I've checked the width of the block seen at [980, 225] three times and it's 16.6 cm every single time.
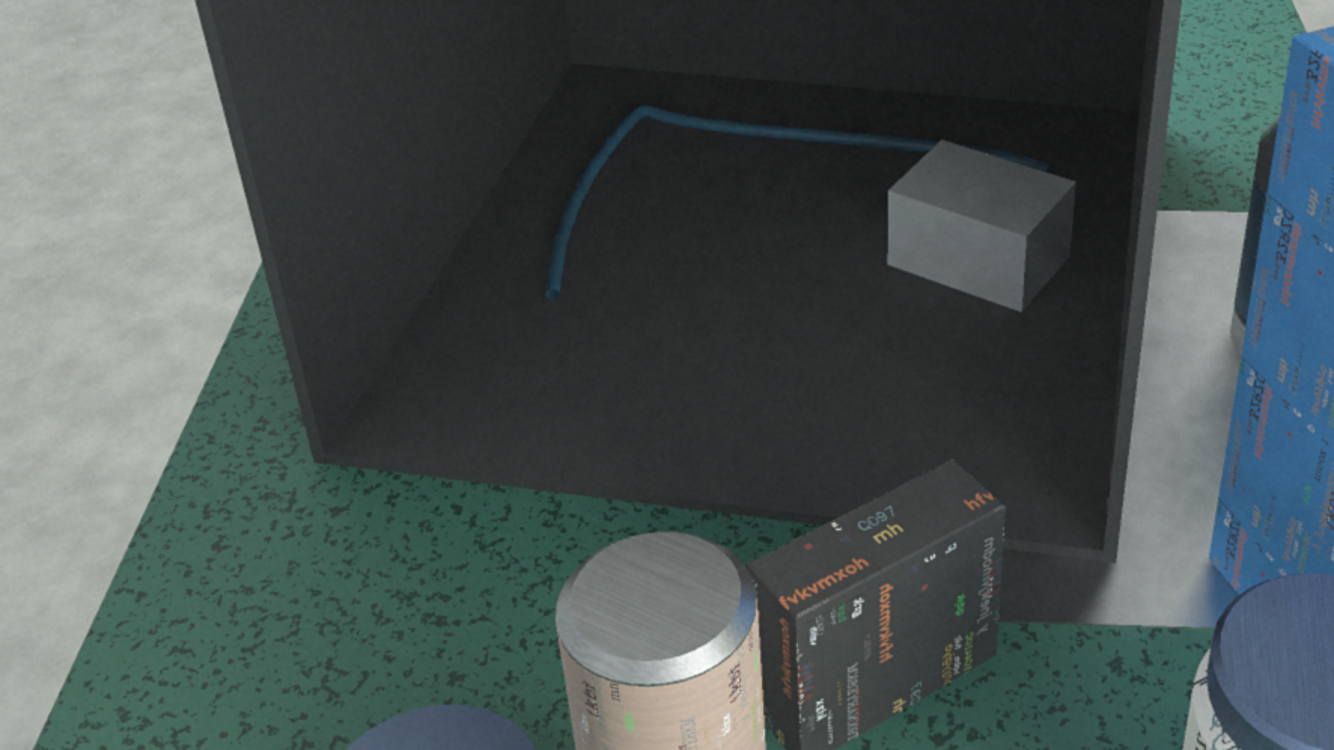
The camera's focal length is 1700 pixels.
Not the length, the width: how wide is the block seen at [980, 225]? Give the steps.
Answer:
Actual size = 16.6 cm, as given
So the width is 16.6 cm.
